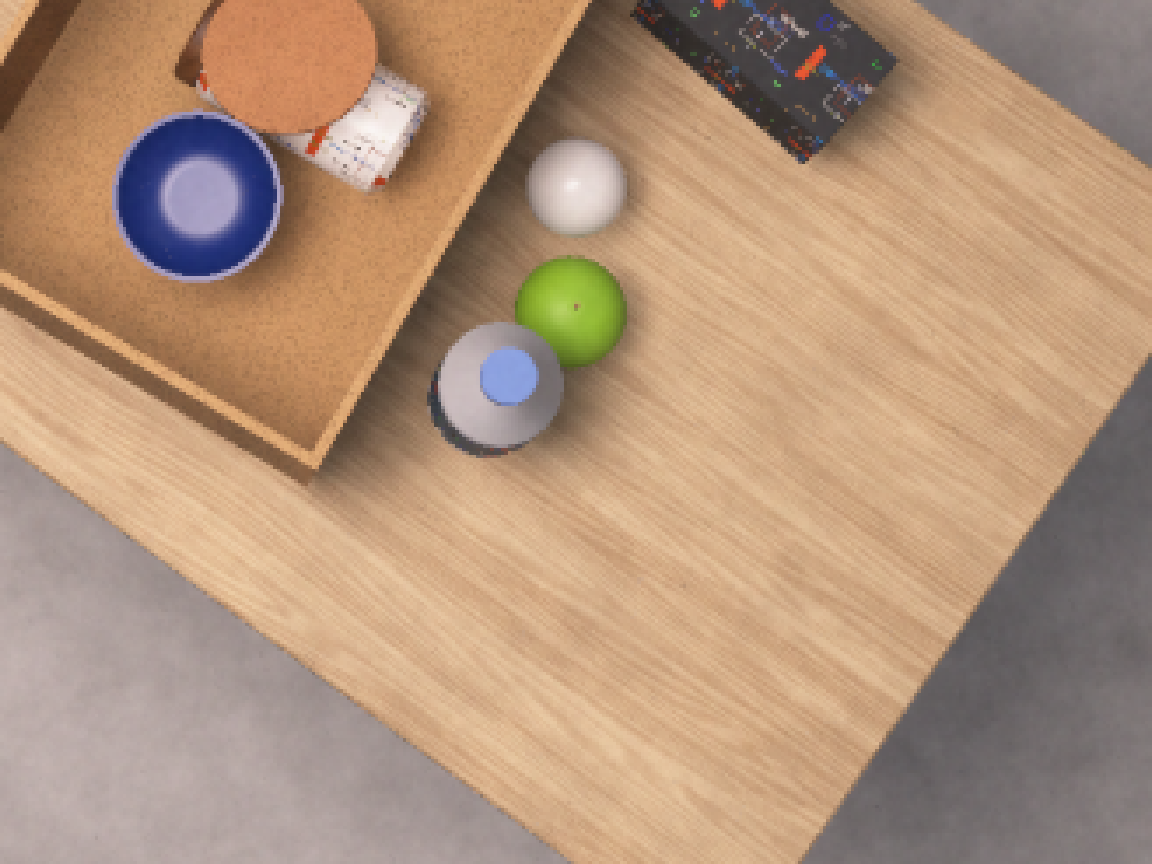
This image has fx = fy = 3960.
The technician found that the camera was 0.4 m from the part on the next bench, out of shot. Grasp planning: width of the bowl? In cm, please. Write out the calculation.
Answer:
Distance from the camera ≈ 220.2 cm
Endpoints: (113, 197), (278, 197)
Size in pixels = 278 - 113 = 165 px
Physical size = distance from the camera * size in pixels / focal length = 220.2 * 165 / 3960 = 9.2 cm
